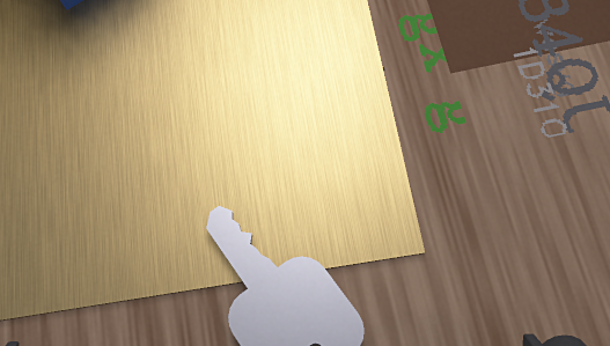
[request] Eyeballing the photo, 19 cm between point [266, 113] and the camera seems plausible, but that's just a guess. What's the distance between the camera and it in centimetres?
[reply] 17.1
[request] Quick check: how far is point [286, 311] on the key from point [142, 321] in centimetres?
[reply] 3.6
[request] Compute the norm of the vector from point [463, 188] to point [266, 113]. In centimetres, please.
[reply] 5.4
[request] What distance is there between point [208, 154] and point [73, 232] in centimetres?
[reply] 4
